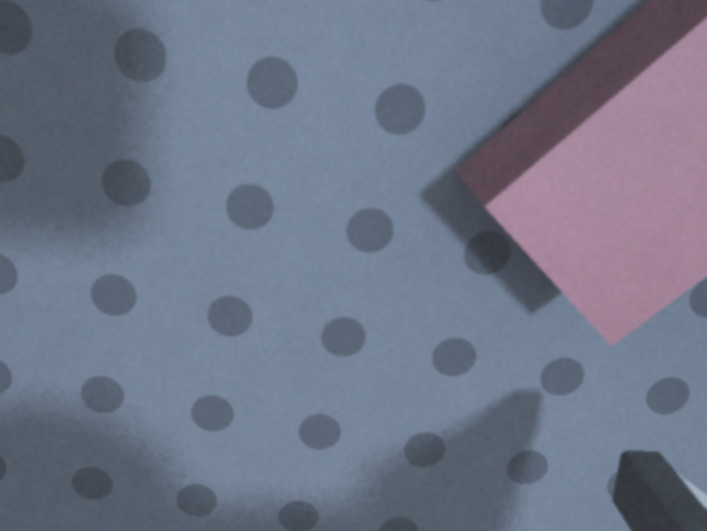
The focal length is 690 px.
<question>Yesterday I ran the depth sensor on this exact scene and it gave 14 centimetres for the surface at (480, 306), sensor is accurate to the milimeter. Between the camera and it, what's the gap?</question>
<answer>From what you told me, 14 centimetres.</answer>
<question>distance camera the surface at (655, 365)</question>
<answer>It's 14.8 centimetres away.</answer>
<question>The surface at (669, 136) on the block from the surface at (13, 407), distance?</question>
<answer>I get 13.4 centimetres.</answer>
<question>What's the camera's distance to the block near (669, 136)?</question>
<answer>The depth is 10.6 centimetres.</answer>
